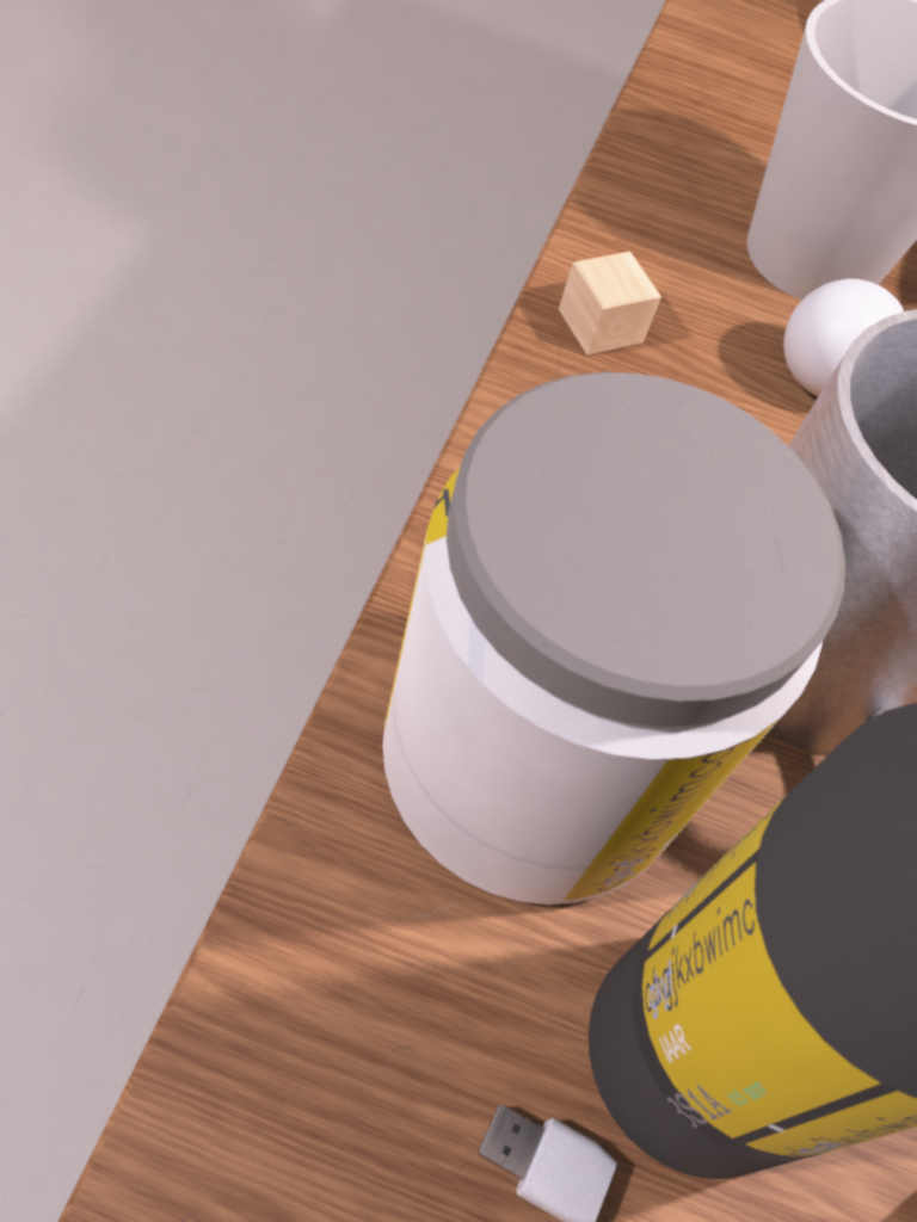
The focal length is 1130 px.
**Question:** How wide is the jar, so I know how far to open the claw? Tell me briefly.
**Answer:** Edge to edge, the jar spans 80 millimetres.

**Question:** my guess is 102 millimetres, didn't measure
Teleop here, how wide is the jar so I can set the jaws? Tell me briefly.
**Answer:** The width of the jar is 80 millimetres.

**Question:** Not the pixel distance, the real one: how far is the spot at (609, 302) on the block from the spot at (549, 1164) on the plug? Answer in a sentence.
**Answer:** The vector from the spot at (609, 302) on the block to the spot at (549, 1164) on the plug has a length of 274 millimetres.

